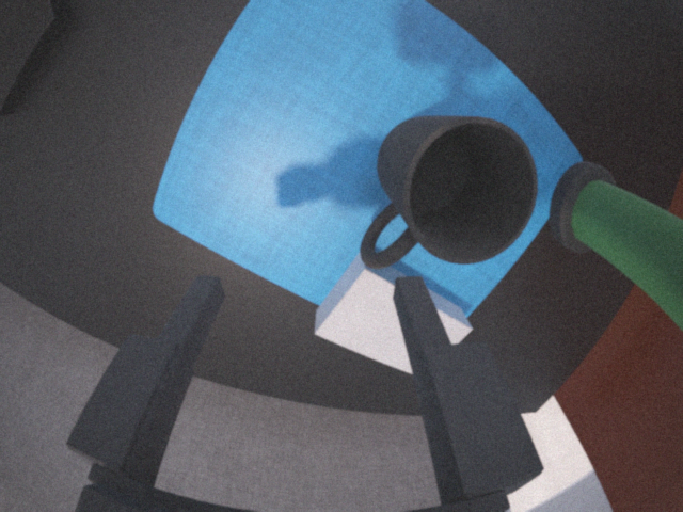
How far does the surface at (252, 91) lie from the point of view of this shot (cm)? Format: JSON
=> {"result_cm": 18}
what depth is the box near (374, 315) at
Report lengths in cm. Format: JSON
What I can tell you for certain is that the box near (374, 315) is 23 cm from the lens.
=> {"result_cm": 23}
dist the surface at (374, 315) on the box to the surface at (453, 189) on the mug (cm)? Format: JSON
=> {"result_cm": 12}
